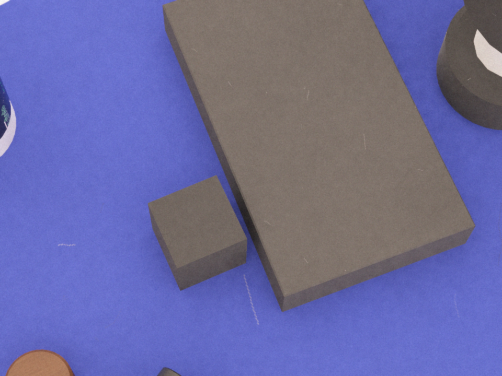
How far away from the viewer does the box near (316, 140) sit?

562 mm

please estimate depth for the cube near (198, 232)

533 mm

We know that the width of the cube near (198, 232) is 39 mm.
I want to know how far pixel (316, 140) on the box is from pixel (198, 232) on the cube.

75 mm

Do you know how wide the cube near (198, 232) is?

39 mm

